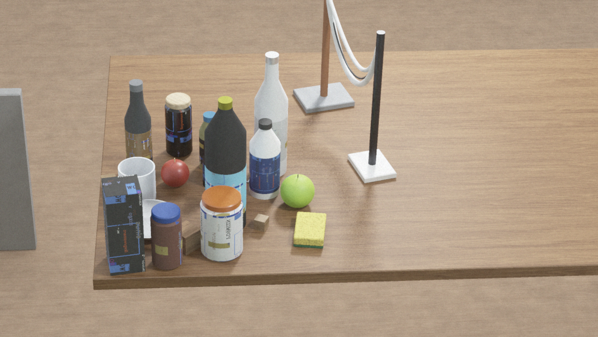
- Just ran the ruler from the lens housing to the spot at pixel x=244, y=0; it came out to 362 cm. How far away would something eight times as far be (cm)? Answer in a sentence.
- That would be 2896 cm.
